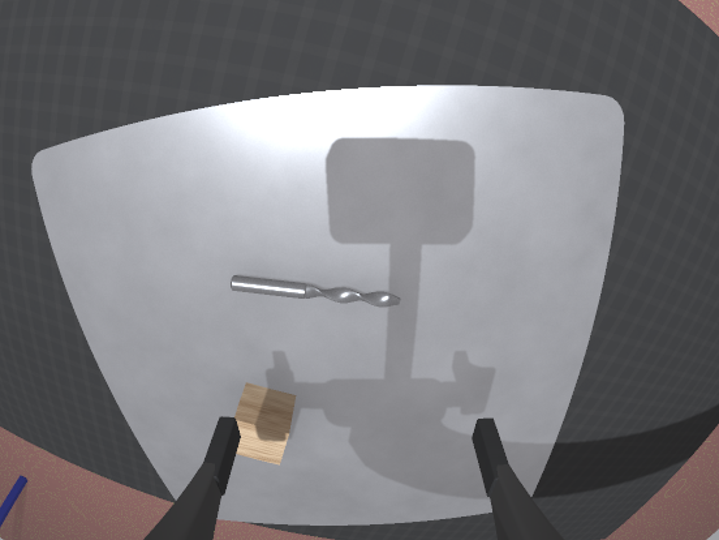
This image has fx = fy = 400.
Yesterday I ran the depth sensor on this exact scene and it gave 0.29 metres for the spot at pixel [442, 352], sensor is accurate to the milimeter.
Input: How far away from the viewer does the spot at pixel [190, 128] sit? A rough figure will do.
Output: 0.22 metres from the camera.
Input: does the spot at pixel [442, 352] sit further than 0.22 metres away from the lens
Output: yes
